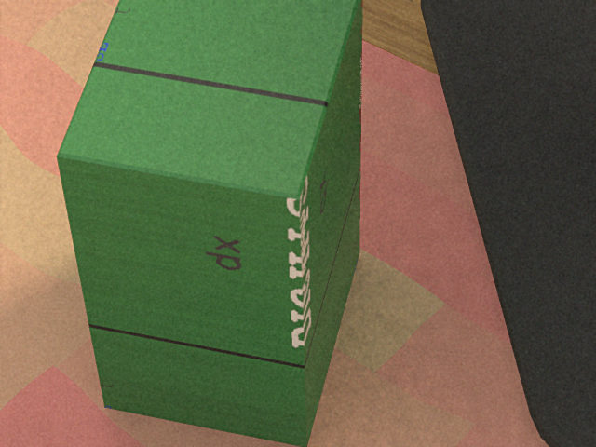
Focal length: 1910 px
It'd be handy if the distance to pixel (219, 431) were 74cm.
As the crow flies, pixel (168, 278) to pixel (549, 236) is 14.5cm.
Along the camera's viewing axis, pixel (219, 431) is 57.7cm out.
